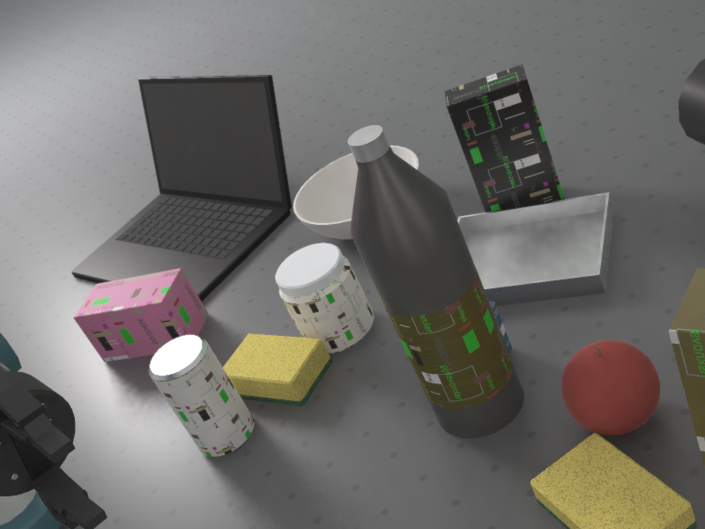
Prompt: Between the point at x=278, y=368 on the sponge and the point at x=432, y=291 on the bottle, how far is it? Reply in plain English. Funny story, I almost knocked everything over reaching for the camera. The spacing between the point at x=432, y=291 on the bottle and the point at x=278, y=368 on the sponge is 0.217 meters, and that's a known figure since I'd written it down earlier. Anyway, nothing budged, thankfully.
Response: It comes to 0.217 meters.

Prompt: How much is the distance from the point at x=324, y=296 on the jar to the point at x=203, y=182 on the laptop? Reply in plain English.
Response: 0.389 meters

